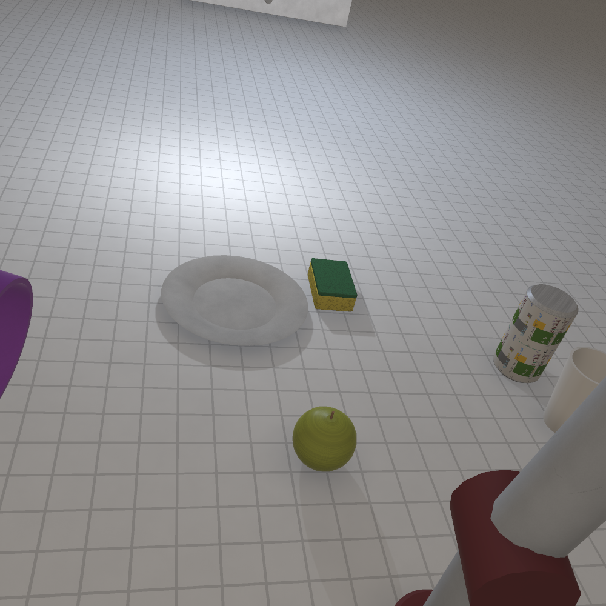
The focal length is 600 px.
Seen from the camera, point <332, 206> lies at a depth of 43.6 inches.
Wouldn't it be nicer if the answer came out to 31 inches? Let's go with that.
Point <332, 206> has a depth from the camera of 43.6 inches.
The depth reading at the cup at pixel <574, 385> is 27.4 inches.
